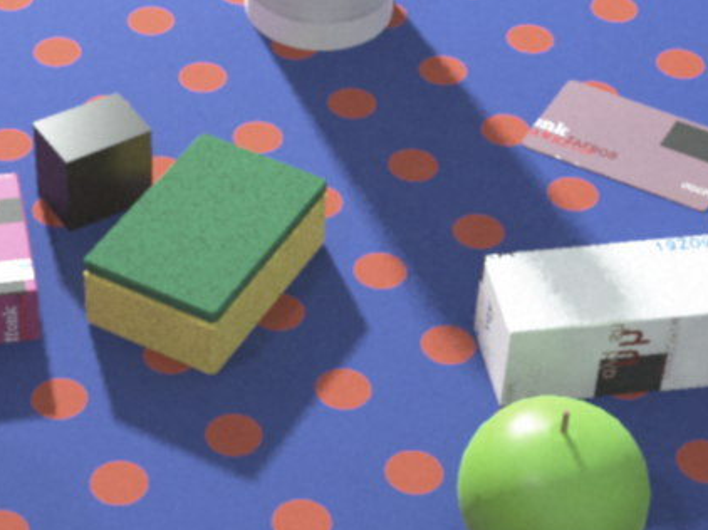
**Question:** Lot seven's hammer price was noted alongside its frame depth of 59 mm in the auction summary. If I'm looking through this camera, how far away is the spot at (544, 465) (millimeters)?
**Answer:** 737 mm.

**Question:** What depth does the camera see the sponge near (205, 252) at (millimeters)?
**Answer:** The depth is 841 mm.

